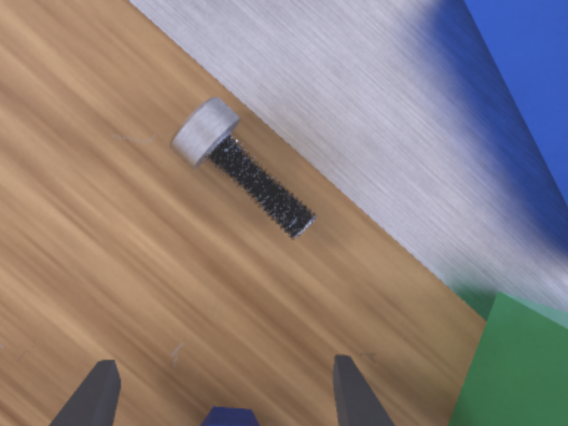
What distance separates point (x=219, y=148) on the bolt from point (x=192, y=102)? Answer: approximately 16 mm
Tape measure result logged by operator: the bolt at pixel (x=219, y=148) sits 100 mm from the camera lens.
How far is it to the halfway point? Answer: 50 mm
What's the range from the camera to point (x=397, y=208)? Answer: approximately 112 mm
